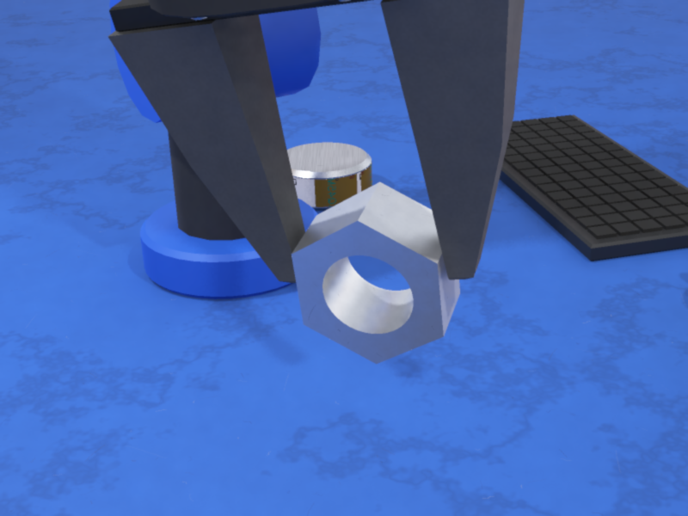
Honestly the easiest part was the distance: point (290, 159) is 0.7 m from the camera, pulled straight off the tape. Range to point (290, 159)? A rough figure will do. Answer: The stated value is 0.7 m.
